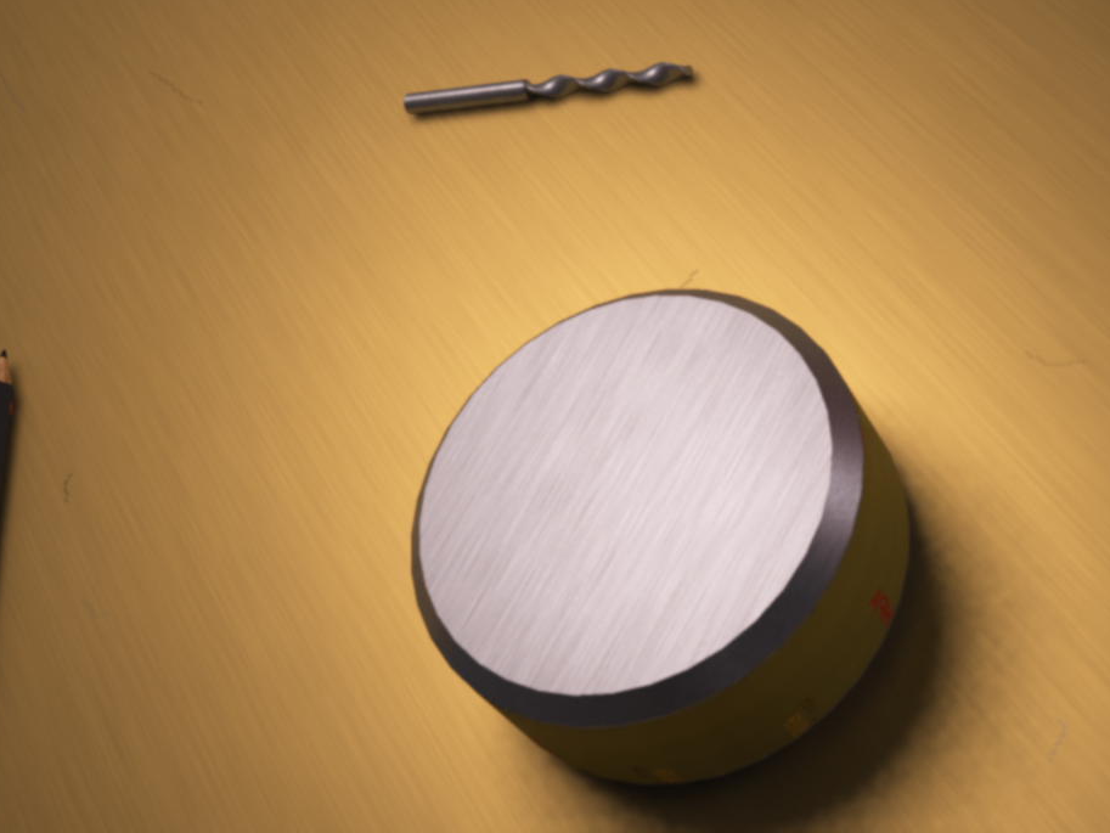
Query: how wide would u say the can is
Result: I'd estimate 8.2 cm.
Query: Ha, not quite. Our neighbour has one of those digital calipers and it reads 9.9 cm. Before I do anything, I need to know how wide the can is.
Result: 9.9 cm wide.
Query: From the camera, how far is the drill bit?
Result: That's 55.5 cm.
